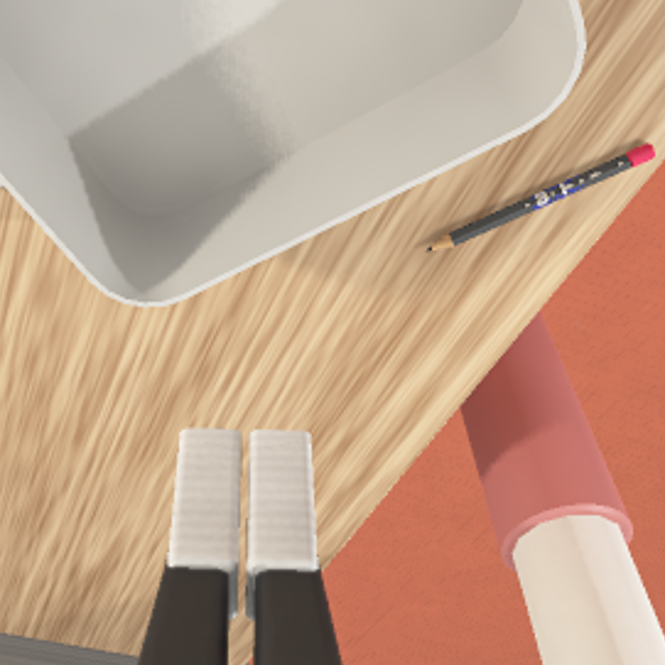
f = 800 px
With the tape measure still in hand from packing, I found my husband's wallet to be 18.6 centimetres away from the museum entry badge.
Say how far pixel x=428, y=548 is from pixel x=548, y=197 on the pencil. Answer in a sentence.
As the crow flies, pixel x=548, y=197 on the pencil to pixel x=428, y=548 is 179.9 centimetres.
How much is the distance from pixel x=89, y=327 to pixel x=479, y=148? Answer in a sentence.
In the real scene, pixel x=89, y=327 and pixel x=479, y=148 are separated by 23.4 centimetres, point to point.
